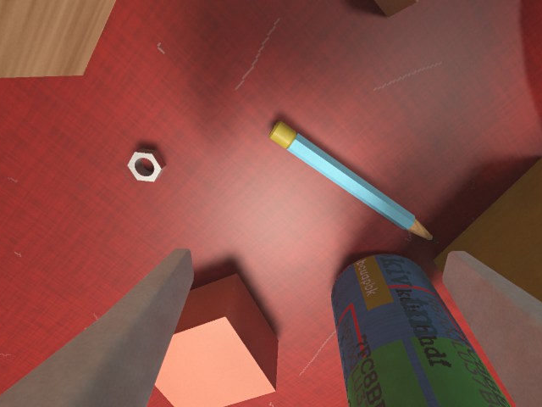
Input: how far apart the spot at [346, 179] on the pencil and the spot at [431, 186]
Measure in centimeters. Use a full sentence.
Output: Between the spot at [346, 179] on the pencil and the spot at [431, 186], the distance is 4.4 centimeters.
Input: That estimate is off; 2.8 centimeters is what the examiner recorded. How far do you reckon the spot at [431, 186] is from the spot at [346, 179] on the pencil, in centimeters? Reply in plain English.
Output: Straight-line distance, the spot at [346, 179] on the pencil to the spot at [431, 186]: 2.8 centimeters.
